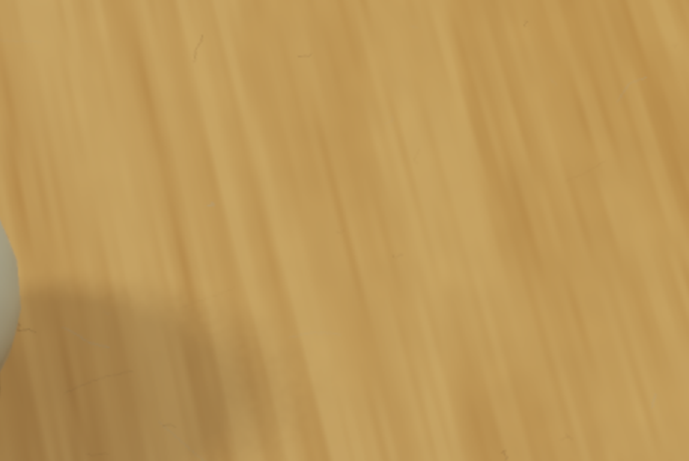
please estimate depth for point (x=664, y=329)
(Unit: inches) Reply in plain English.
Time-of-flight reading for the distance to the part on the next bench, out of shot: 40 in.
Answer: It's roughly 33.1 in from the lens.
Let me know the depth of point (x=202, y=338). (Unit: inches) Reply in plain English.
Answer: Roughly 33 in.
